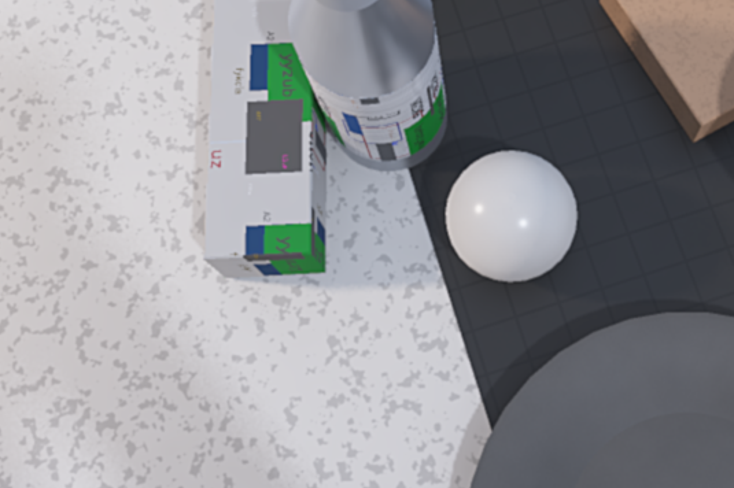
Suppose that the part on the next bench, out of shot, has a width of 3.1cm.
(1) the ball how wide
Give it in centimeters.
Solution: My estimate is 5.5cm.
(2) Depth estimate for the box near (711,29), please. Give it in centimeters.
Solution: I'd say 46.9cm.
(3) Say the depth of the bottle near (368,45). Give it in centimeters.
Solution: The depth is 36.2cm.
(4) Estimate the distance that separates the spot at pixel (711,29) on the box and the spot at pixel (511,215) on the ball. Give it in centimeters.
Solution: That's roughly 14.2cm.
